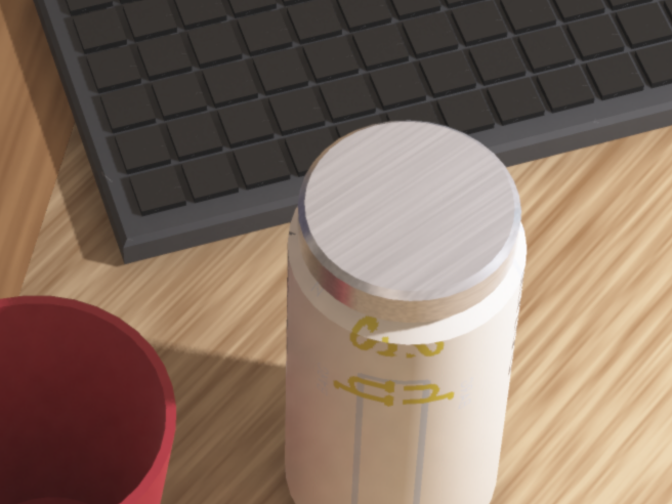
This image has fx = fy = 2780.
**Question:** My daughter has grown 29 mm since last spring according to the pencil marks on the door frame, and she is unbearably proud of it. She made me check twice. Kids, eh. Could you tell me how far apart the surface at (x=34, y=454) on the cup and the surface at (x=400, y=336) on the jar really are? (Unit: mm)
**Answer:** 157

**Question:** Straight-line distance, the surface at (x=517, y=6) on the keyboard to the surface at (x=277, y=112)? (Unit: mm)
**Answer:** 101

